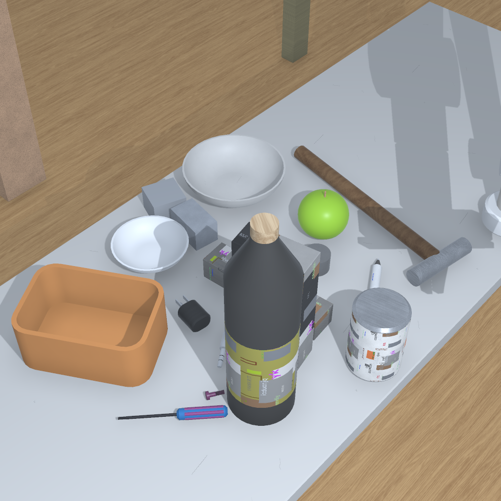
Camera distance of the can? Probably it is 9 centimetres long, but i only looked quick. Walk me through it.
Actual size ≈ 12.6 cm
Edge pixels: (367, 381), (386, 288)
Apparent size = √((386 − 367)² + (381 − 288)²) = 95 px
Focal length ≈ 840 px
Depth = focal length × actual size / apparent size = 840 × 12.6 / 95 = 111.4 cm
